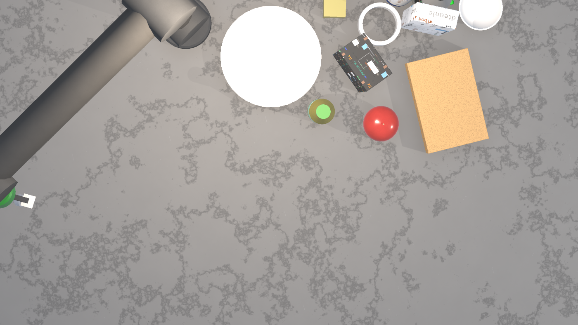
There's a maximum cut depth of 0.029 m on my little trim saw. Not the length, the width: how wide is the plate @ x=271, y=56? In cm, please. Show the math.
Distance ≈ 199.8 cm
Opposite edges: (235, 92), (306, 21)
Size in pixels = sqrt((306 - 235)^2 + (92 - 21)^2) = 100 px
Focal length ≈ 920 px
Real size = distance * size in pixels / focal length = 199.8 * 100 / 920 = 21.7 cm
